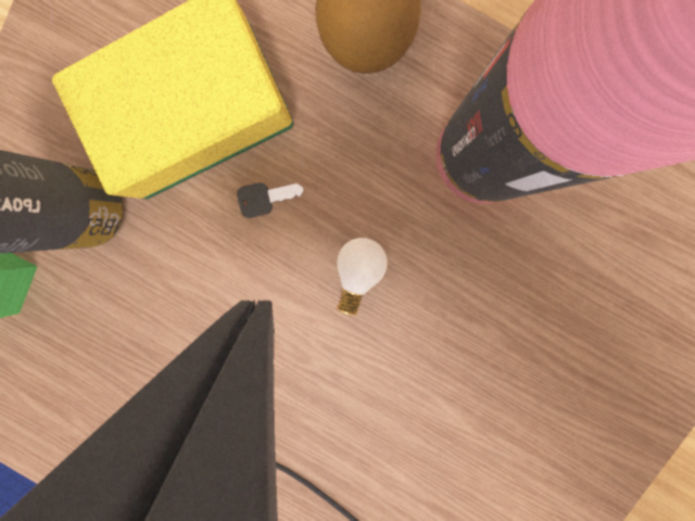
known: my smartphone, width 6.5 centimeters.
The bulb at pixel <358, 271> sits 20.1 centimeters from the camera.
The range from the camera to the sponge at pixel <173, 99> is 19.4 centimeters.
